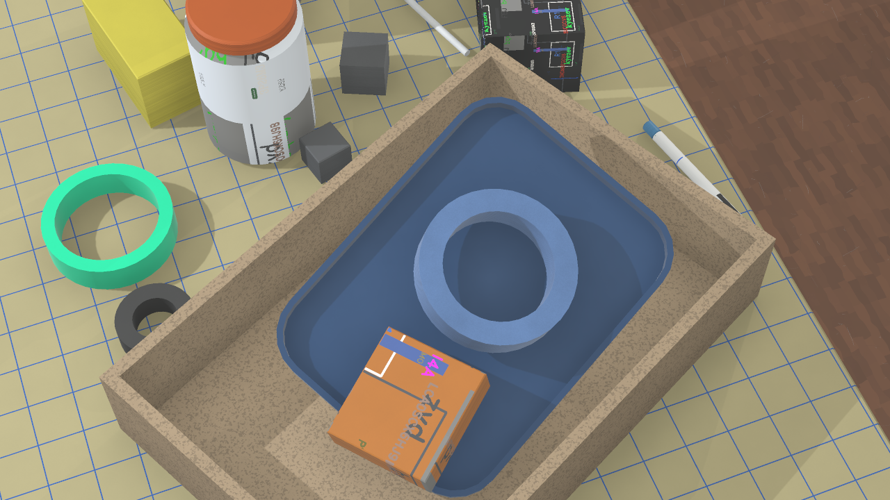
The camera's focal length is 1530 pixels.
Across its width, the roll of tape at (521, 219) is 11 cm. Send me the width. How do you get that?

Real size = 11.0 cm (your figure)
So the width is 11.0 cm.
